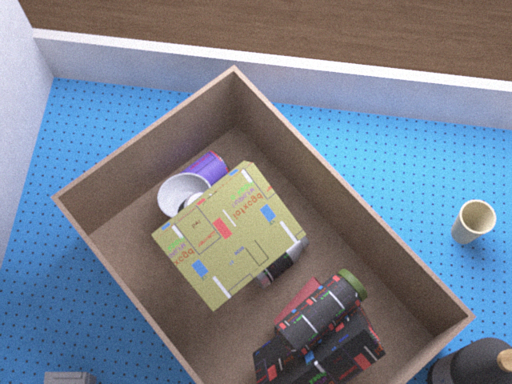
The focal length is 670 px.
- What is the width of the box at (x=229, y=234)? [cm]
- 20.2 cm
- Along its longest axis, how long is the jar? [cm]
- 15.4 cm
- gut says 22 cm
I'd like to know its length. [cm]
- 15.4 cm
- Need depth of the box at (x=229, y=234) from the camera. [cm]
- 110.5 cm
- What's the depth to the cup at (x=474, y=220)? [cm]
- 130.4 cm
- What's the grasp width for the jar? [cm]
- 6.5 cm
